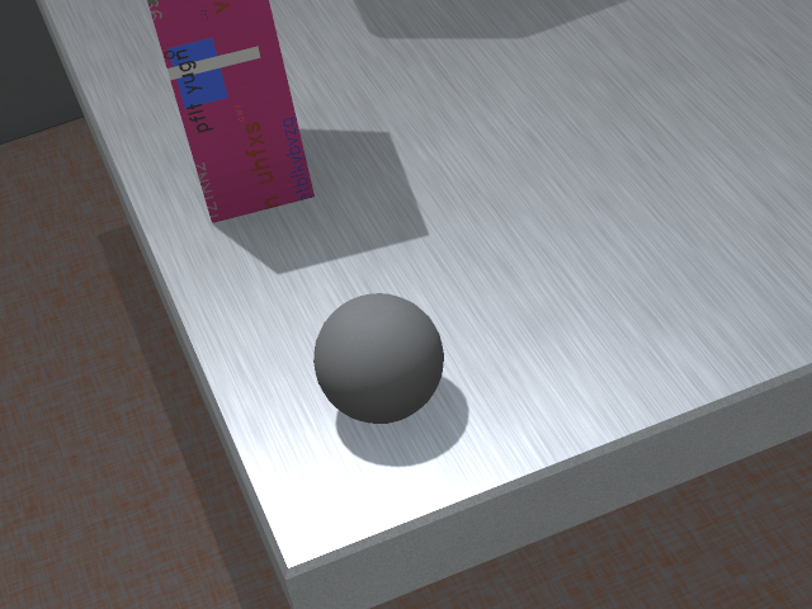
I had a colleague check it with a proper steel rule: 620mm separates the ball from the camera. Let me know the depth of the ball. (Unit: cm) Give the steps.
Depth ≈ 62.0 cm (given)
So the depth is 62.0 cm.
